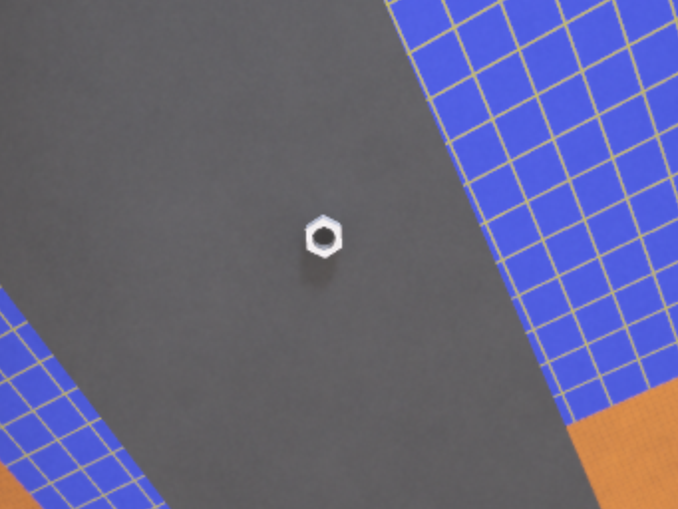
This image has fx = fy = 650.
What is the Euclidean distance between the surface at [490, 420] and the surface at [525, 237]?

Approx. 0.1 m

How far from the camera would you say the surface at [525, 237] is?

Approx. 0.313 m

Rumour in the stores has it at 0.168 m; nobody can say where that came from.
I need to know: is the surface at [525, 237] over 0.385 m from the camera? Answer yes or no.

No

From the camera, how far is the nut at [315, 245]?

Approx. 0.303 m

